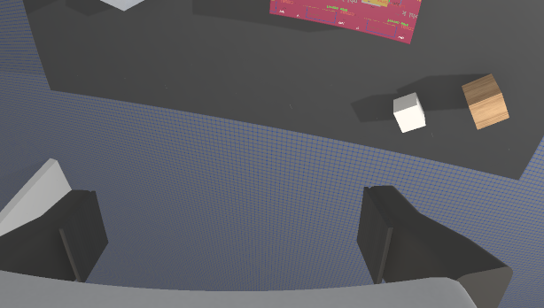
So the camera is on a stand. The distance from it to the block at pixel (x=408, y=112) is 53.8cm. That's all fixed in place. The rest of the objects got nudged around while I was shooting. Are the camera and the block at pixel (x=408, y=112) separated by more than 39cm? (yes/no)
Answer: Yes.
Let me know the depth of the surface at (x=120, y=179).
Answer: Depth: 294.8cm.
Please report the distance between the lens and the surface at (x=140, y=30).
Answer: 63.1cm.
